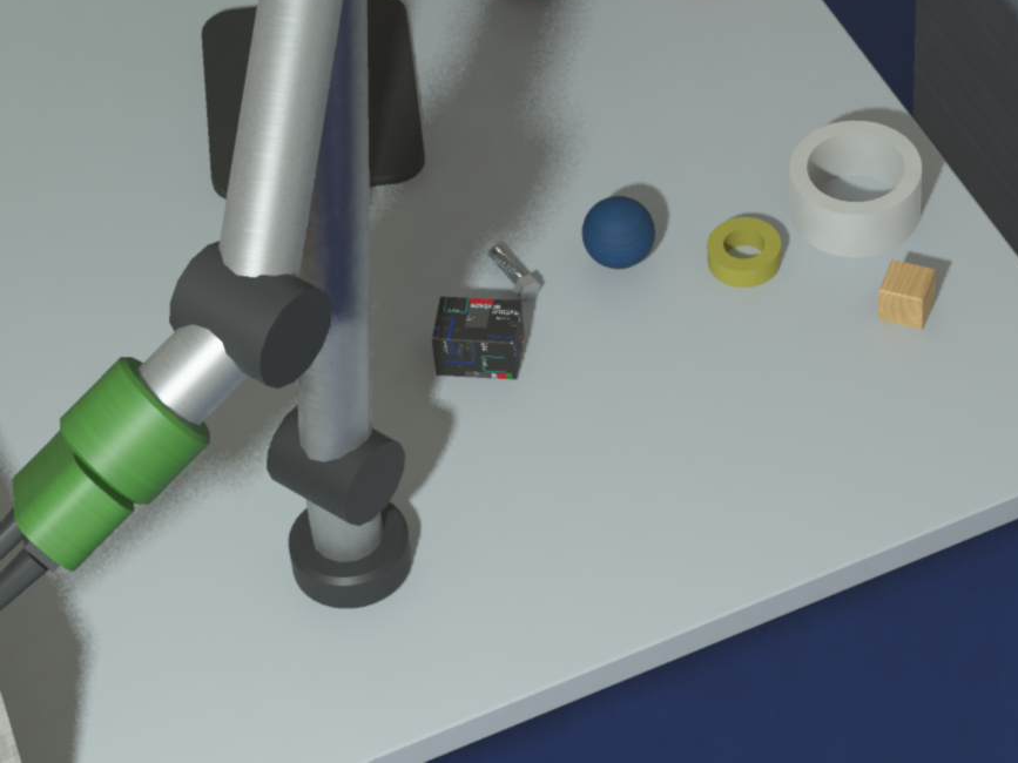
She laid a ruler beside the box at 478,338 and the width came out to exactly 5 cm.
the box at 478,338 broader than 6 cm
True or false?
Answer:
false
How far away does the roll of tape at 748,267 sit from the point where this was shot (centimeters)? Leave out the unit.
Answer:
197
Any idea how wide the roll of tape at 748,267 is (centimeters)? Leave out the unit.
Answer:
4
